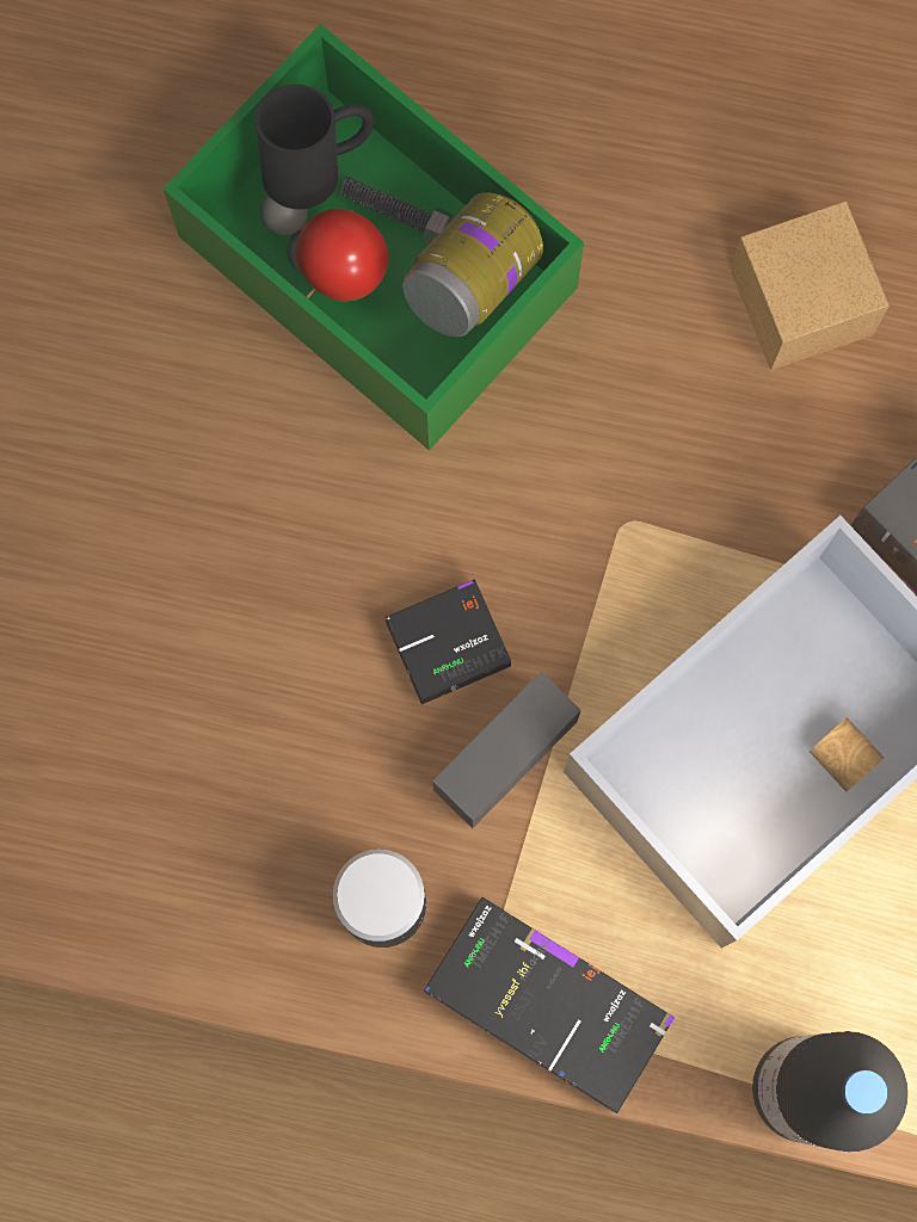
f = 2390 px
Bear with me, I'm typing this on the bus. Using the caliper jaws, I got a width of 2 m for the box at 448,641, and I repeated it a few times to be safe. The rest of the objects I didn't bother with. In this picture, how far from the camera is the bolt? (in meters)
2.12 m

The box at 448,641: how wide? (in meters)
It looks closer to 0.08 m, so I'd double-check that 2 m.

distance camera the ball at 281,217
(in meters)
2.09 m

